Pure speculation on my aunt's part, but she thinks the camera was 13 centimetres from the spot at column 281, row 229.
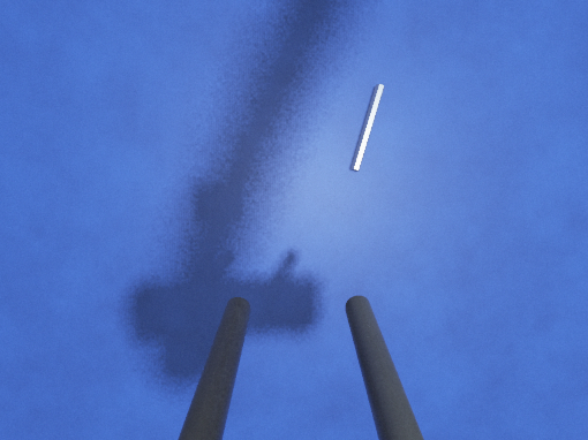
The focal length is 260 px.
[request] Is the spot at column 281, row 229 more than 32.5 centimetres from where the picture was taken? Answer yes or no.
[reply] no
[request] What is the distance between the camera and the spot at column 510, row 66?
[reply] 22.3 centimetres
